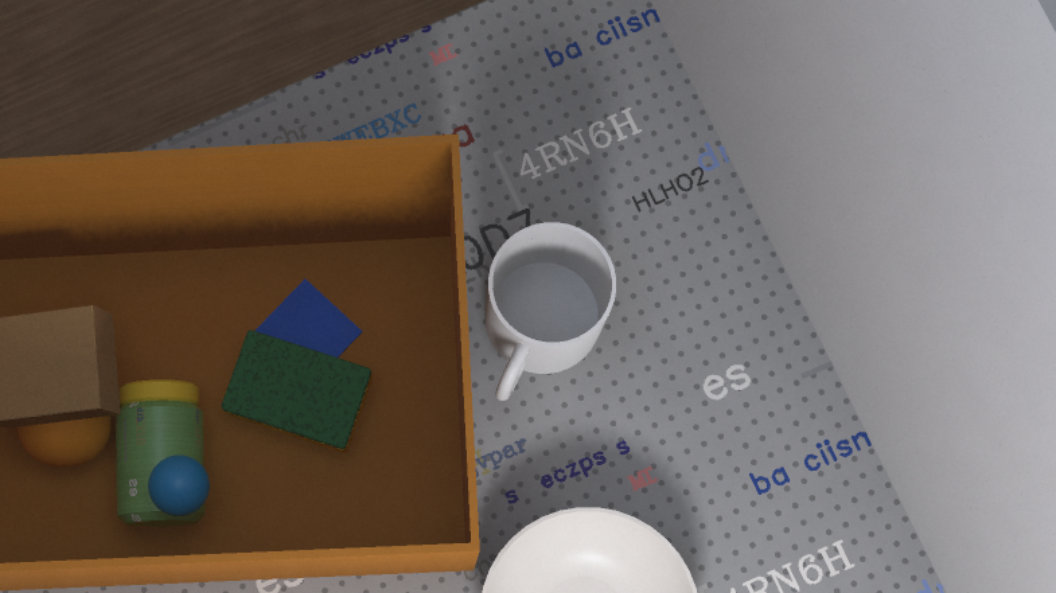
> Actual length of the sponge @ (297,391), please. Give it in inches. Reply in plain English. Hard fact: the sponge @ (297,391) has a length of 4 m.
I think there's been a mix-up: it looks like 4 in, not 4 m.
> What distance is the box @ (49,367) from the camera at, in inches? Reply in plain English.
Looks like 41 in.
